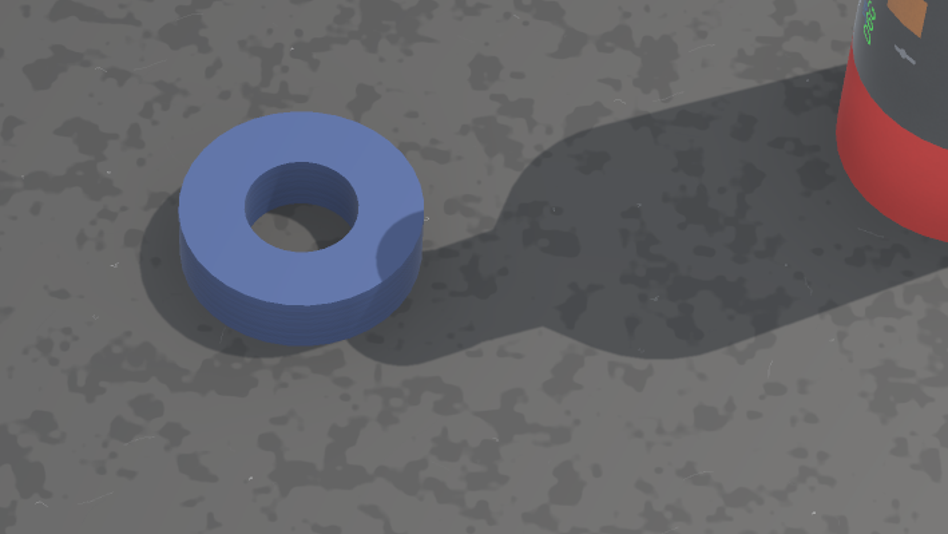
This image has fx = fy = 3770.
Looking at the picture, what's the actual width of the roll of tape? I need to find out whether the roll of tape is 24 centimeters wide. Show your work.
Distance from the camera: about 104.9 cm
Opposite edges: (179, 228), (423, 228)
Size in the image = 423 - 179 = 244 px
Real size = distance from the camera * size in the image / focal length = 104.9 * 244 / 3770 = 6.8 cm
